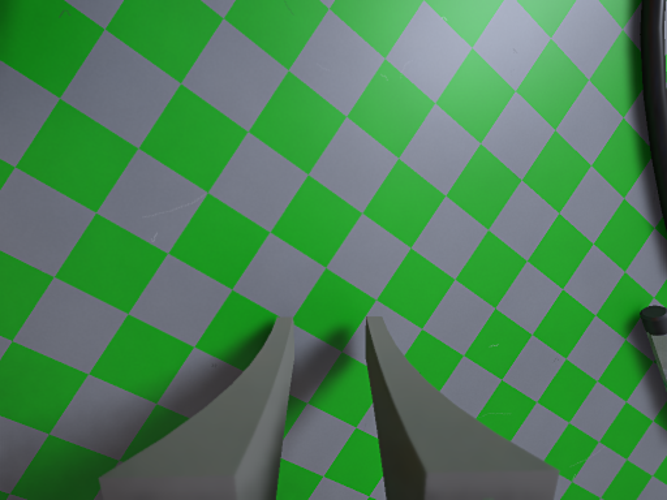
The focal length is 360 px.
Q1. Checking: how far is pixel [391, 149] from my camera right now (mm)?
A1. Measured from the camera, pixel [391, 149] is 117 mm away.

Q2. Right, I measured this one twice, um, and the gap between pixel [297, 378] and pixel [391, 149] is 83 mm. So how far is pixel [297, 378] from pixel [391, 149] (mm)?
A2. From pixel [297, 378] to pixel [391, 149] it is 83 mm.

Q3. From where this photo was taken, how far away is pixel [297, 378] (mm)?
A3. Seen from the camera, pixel [297, 378] lies at a depth of 122 mm.

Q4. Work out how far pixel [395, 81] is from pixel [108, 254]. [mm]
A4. The distance from pixel [395, 81] to pixel [108, 254] is 101 mm.

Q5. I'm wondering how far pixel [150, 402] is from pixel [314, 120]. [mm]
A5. The Euclidean distance from pixel [314, 120] to pixel [150, 402] measures 102 mm.

